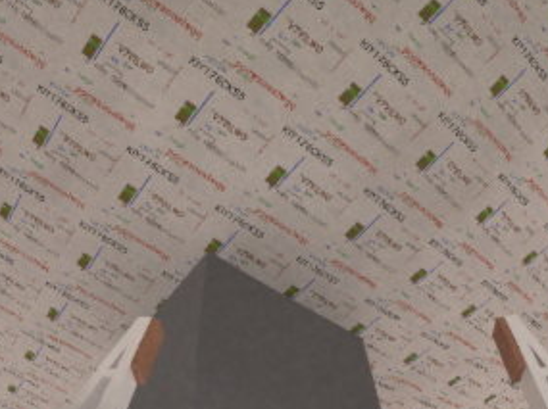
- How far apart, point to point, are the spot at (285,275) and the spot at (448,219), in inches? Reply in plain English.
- I'd say 20 in.
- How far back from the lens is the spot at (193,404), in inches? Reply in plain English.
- It's about 35 in away.
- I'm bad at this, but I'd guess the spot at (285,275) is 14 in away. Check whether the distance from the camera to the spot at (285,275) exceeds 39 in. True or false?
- true
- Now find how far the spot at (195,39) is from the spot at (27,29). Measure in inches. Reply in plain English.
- Around 17 in.
